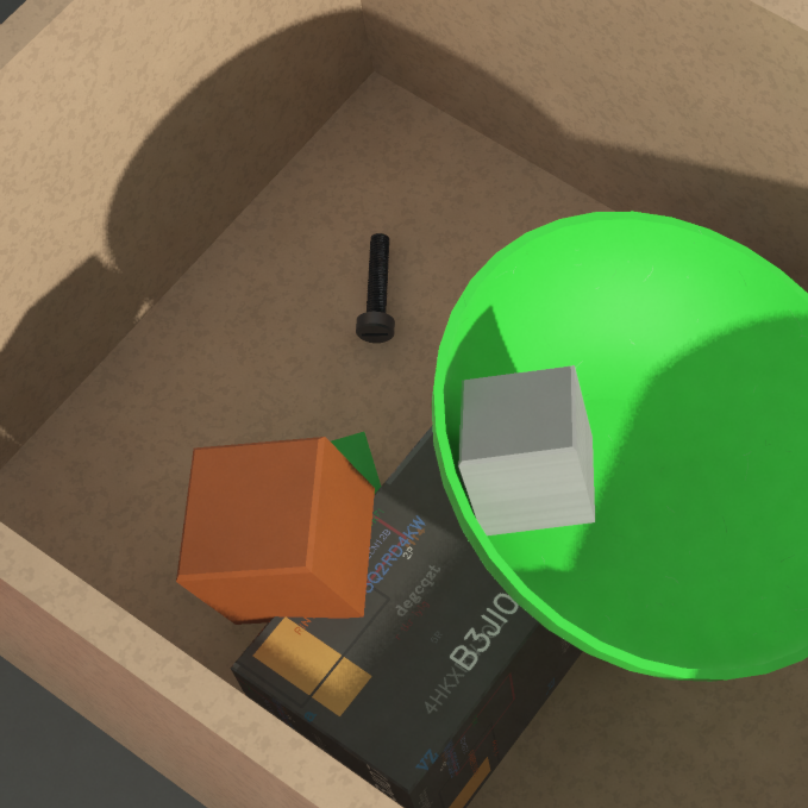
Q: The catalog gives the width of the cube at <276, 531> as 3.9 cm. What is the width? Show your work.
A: Real span ≈ 3.9 cm (as stated)
There's nothing to calculate: the width is 3.9 cm.
